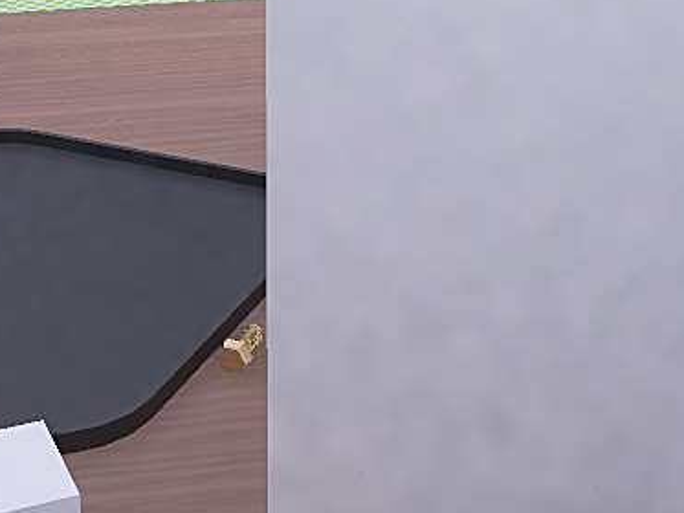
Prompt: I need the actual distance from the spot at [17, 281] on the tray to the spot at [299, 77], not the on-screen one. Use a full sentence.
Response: Between the spot at [17, 281] on the tray and the spot at [299, 77], the distance is 39.9 cm.

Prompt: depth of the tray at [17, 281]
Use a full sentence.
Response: The tray at [17, 281] sits 80.6 cm from the camera.

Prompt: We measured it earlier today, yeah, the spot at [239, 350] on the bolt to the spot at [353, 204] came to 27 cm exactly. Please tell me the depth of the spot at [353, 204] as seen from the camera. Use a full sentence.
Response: In camera coordinates, the spot at [353, 204] has a depth of 46.1 cm.

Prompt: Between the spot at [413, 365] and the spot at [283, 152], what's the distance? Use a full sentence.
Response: Measured in 3D, the distance from the spot at [413, 365] to the spot at [283, 152] is 8.4 cm.

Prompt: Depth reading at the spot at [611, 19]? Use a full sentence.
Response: The camera sees the spot at [611, 19] at a depth of 41.5 cm.

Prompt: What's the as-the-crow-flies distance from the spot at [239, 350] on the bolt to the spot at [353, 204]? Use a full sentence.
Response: Between the spot at [239, 350] on the bolt and the spot at [353, 204], the distance is 27 cm.

